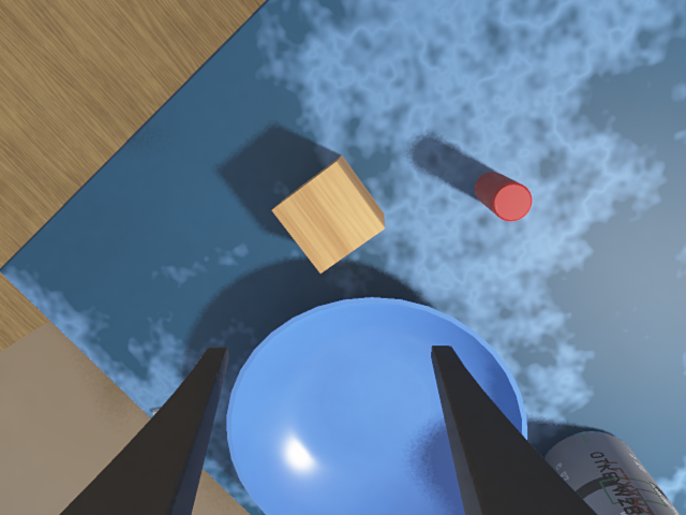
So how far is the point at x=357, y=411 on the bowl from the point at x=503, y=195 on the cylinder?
0.183 m
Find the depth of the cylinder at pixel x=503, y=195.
0.267 m
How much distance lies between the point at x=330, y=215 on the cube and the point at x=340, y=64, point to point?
0.093 m
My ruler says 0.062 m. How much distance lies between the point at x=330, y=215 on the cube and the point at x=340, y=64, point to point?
0.062 m
